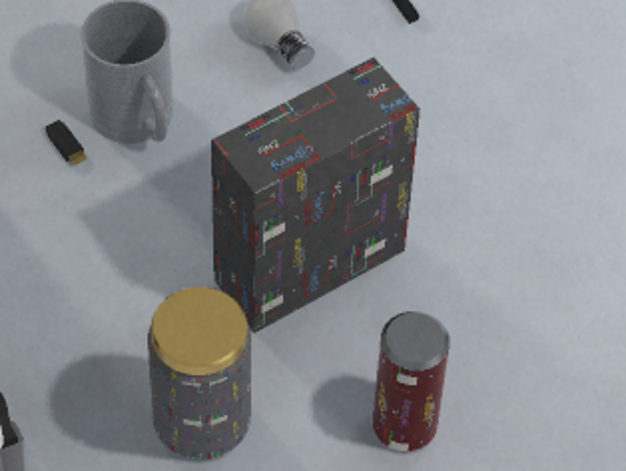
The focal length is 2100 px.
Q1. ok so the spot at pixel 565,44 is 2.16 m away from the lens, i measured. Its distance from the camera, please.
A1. 2.16 m

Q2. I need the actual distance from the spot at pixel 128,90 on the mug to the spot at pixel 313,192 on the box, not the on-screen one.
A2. Around 0.27 m

